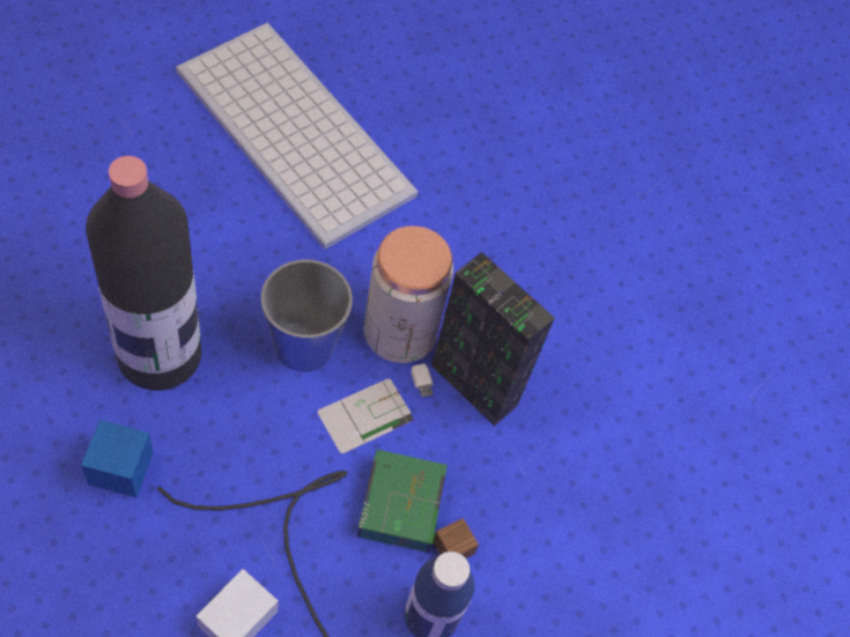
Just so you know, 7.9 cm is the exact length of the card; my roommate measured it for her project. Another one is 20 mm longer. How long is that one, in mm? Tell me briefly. Going by the figure you gave, it's 99 mm.
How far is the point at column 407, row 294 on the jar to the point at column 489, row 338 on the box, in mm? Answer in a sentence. Between the point at column 407, row 294 on the jar and the point at column 489, row 338 on the box, the distance is 83 mm.
